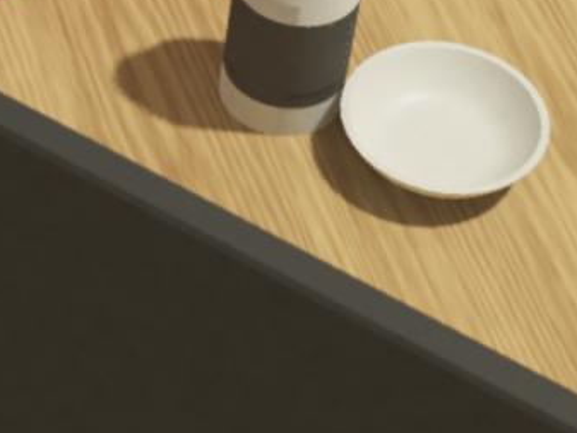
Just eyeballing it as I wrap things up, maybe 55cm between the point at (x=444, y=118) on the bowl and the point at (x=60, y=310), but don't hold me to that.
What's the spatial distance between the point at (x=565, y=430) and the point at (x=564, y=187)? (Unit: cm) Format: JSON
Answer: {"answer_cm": 64.8}
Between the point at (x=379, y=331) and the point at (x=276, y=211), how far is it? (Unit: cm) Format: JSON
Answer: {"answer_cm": 61.1}
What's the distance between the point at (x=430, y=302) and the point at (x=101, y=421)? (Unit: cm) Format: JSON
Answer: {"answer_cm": 54.1}
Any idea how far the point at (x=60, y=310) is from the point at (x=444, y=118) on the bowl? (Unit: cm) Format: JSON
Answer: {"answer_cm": 61.6}
